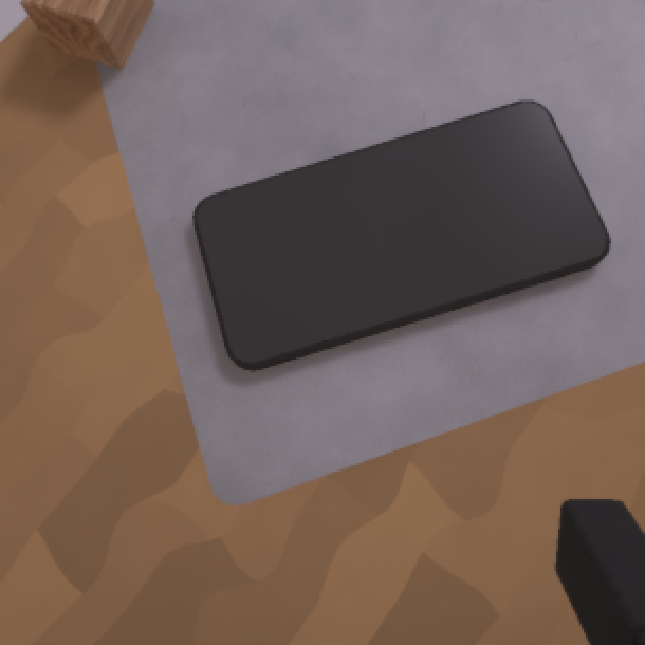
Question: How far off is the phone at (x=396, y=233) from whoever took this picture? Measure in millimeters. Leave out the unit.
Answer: 269

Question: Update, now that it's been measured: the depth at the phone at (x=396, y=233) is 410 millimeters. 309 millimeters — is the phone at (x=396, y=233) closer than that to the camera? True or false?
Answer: False

